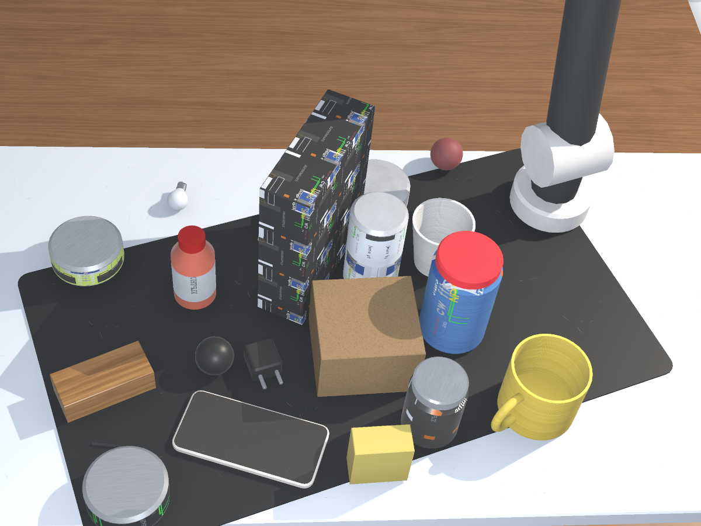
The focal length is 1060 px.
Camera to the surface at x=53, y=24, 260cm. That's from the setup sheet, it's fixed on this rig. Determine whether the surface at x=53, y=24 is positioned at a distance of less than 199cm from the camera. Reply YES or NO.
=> NO
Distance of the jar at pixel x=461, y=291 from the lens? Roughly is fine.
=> About 111cm
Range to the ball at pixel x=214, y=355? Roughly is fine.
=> About 114cm
